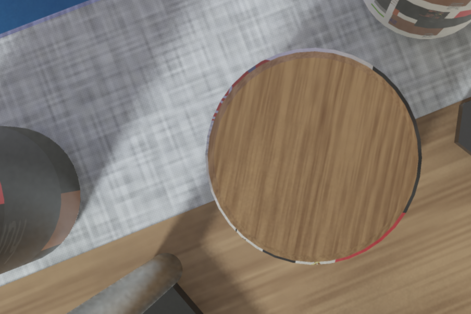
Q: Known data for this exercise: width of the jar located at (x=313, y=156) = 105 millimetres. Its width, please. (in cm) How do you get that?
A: True size = 10.5 cm (from the question)
No estimate is needed, so the answer is 10.5 cm.
